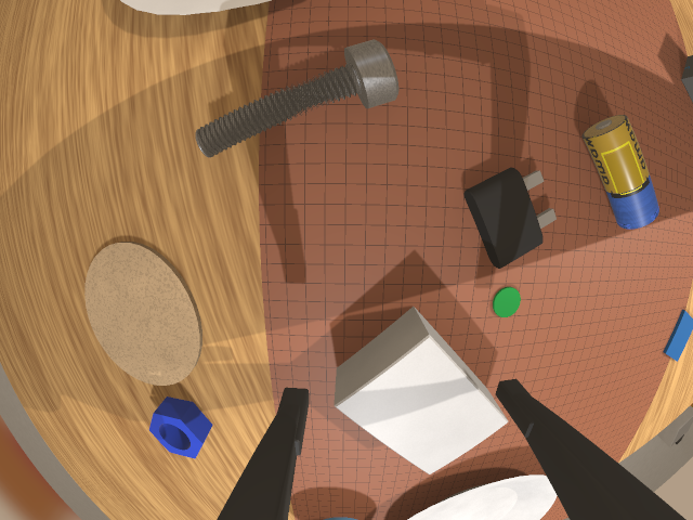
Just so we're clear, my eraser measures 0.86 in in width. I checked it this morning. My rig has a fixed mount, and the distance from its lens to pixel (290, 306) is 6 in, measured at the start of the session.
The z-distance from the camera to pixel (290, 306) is 6 in.
